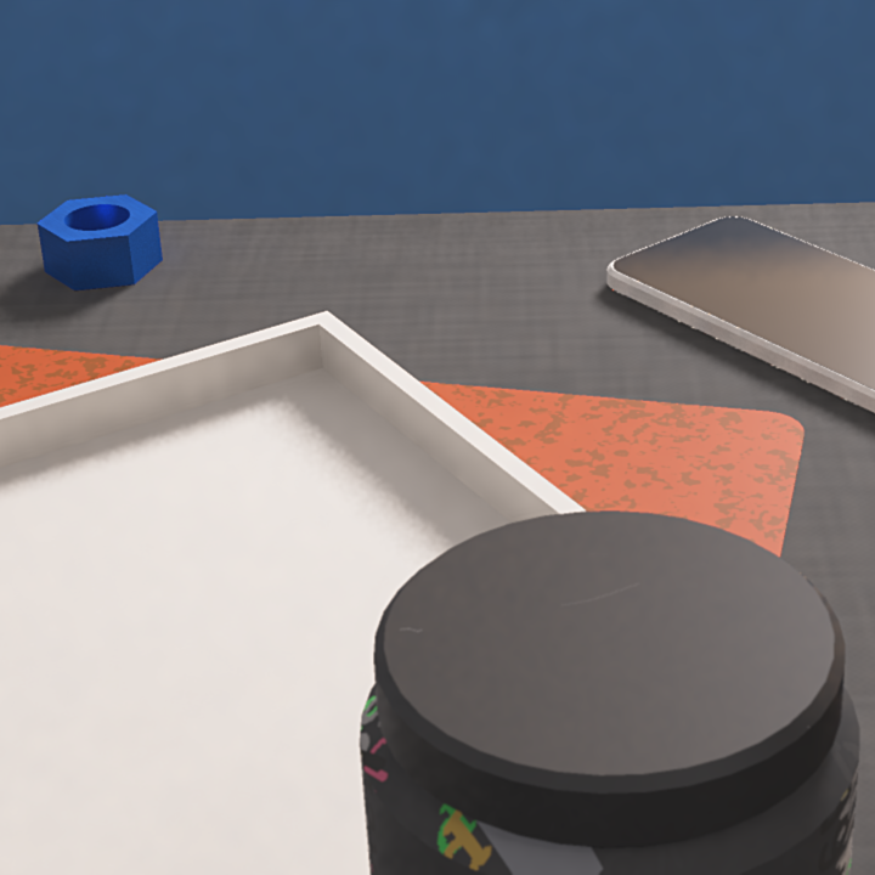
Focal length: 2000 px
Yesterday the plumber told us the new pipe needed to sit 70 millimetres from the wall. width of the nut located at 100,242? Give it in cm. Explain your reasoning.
Depth ≈ 74.5 cm
Edges: (41, 248), (159, 236)
Apparent size = sqrt((159 - 41)^2 + (248 - 236)^2) = 119 px
True size = depth * apparent size / focal length = 74.5 * 119 / 2000 = 4.4 cm
